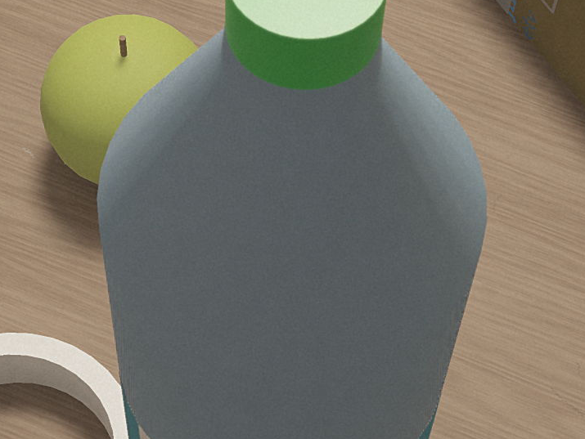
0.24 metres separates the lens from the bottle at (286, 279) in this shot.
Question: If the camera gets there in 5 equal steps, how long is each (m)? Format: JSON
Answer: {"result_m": 0.048}

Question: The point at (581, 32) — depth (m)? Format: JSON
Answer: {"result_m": 0.468}

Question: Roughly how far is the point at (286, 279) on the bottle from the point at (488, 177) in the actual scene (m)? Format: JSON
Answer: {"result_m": 0.241}

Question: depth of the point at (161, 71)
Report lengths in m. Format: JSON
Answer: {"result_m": 0.433}

